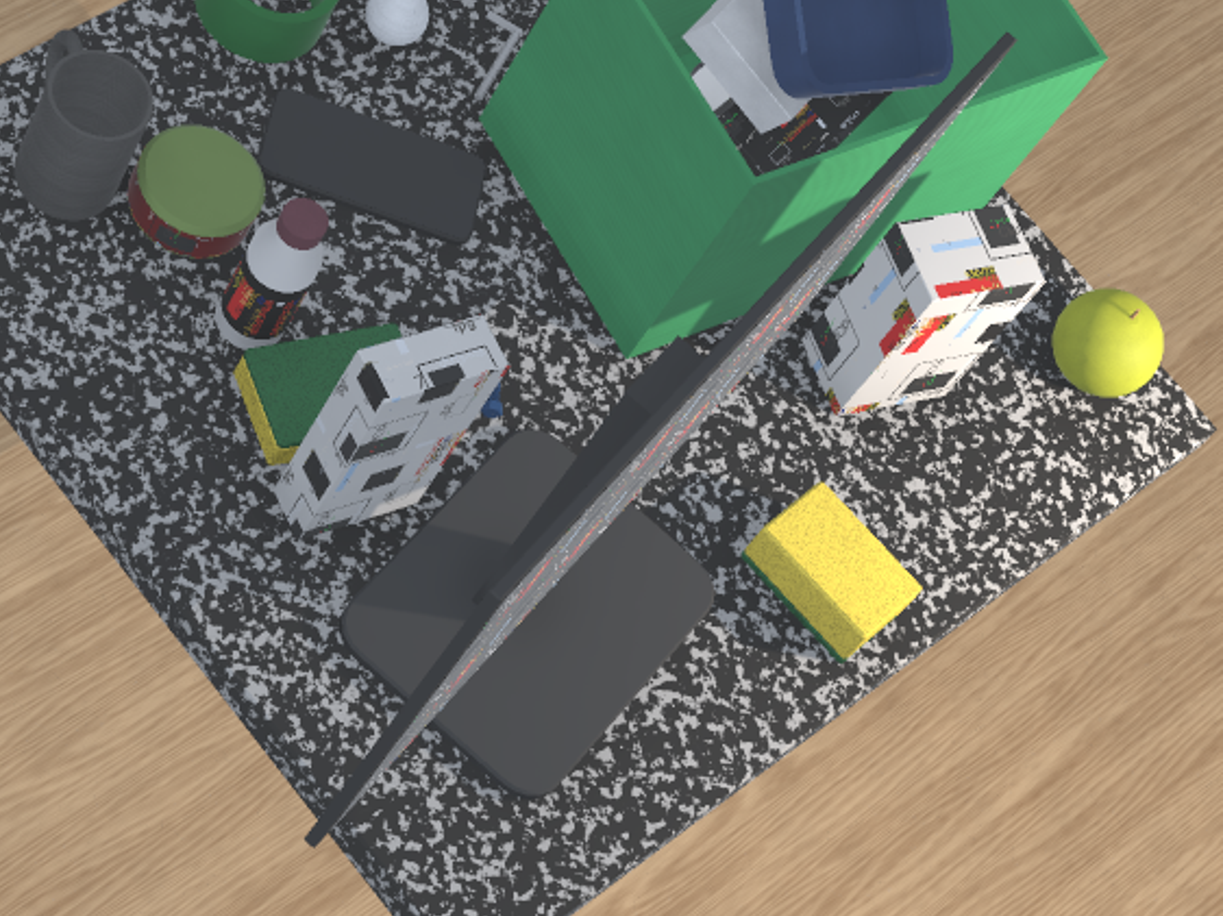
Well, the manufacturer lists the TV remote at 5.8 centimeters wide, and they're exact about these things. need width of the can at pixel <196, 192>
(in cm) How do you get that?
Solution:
Distance ≈ 232.4 cm
Edge pixels: (137, 162), (253, 220)
Apparent size = √((253 − 137)² + (220 − 162)²) = 130 px
Focal length ≈ 3630 px
Actual size = distance × apparent size / focal length = 232.4 × 130 / 3630 = 8.3 cm
